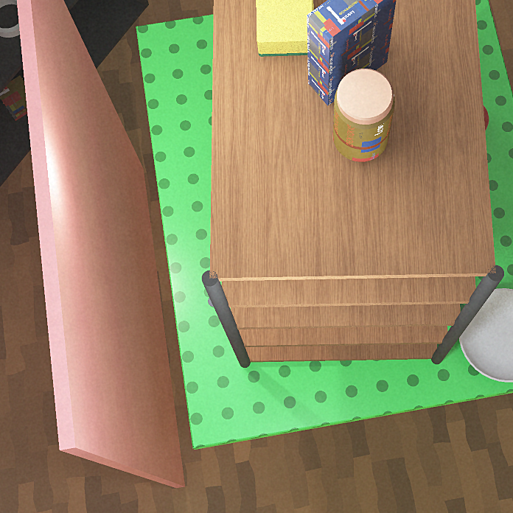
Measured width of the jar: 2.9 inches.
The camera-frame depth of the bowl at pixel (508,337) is 80.1 inches.
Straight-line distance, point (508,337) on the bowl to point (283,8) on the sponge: 36.3 inches.
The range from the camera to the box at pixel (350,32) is 50 inches.
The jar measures 2.9 inches across.
